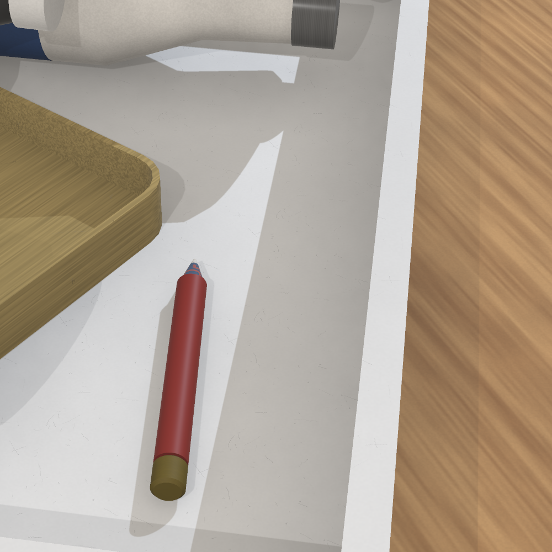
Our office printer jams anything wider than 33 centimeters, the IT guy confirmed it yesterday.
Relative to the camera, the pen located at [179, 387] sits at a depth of 36.1 centimeters.
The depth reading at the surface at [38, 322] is 39 centimeters.
